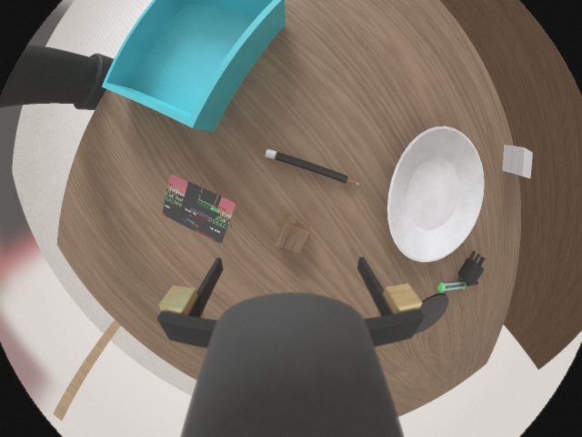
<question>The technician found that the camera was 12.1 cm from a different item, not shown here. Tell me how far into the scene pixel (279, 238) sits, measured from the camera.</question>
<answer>18.9 cm</answer>
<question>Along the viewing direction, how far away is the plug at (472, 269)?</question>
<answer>21 cm</answer>
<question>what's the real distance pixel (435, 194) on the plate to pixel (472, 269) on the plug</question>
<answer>15.7 cm</answer>
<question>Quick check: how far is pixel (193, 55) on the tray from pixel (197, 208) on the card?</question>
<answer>17.6 cm</answer>
